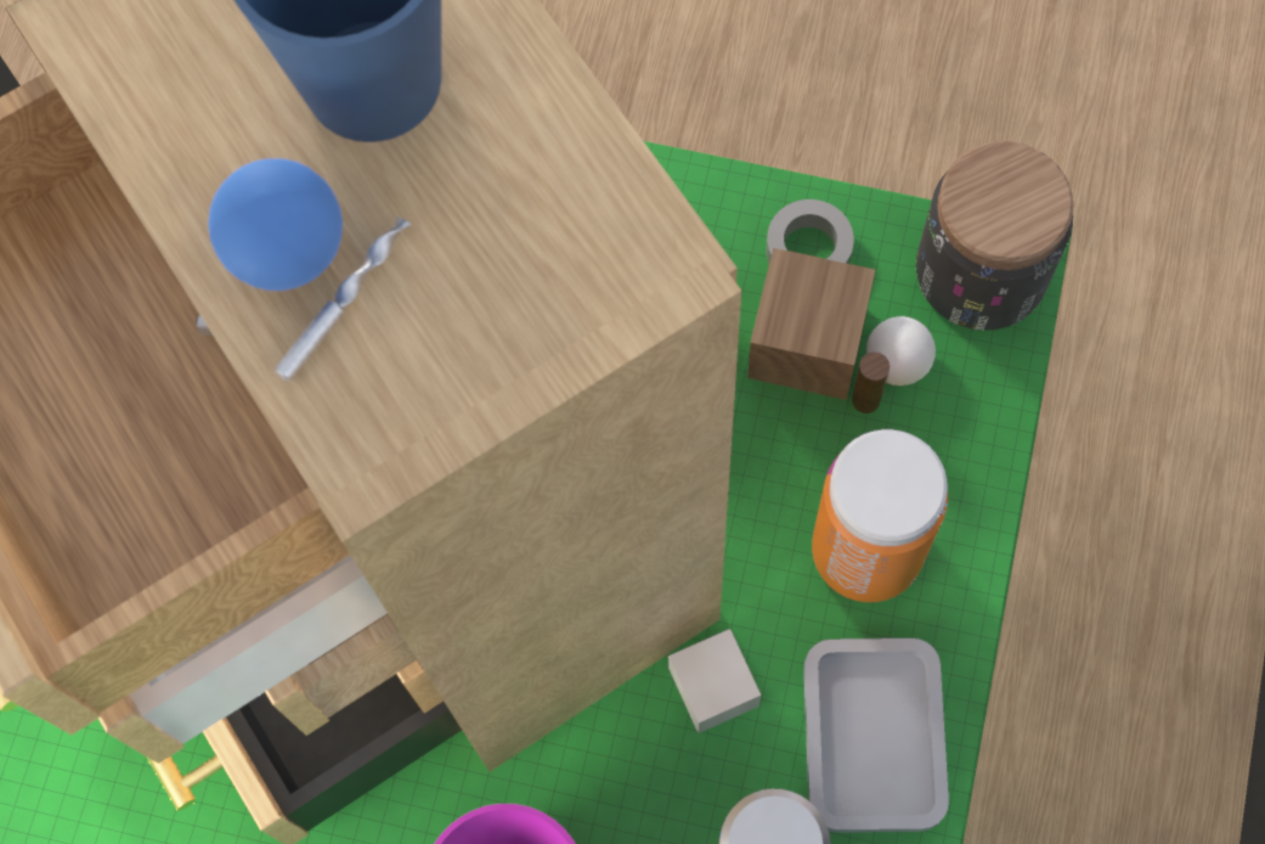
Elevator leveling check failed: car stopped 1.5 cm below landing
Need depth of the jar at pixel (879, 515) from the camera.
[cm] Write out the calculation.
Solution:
Physical size ~ 6.0 cm
Edges: (822, 497), (935, 535)
Apparent size = sqrt((935 - 822)**2 + (535 - 497)**2) = 119 px
Focal length ~ 1960 px
Depth = focal length * physical size / apparent size = 1960 * 6.0 / 119 = 98.8 cm
